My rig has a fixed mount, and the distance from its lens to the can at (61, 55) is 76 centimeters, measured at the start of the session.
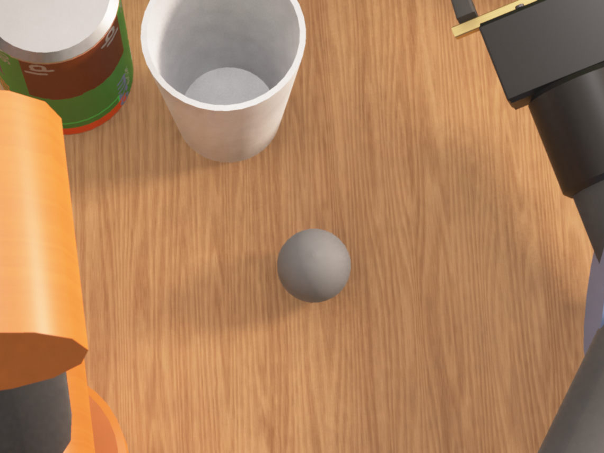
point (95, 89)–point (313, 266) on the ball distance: 12 centimeters
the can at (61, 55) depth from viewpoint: 76 centimeters
